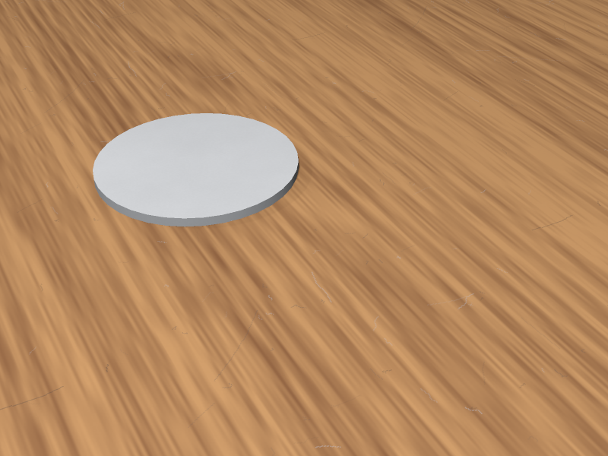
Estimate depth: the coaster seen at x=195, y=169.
41.4 centimeters.
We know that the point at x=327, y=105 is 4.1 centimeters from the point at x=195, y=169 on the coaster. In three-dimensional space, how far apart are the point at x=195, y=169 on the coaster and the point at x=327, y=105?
4.1 centimeters.
